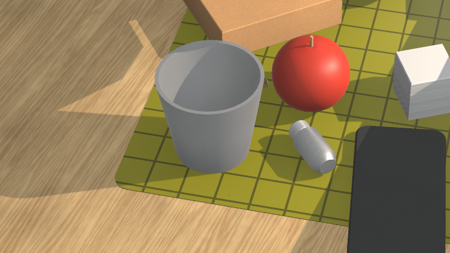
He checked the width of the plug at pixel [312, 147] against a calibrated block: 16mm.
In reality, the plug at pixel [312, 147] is 16mm wide.
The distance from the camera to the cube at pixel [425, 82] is 810mm.
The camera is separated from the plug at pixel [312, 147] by 788mm.
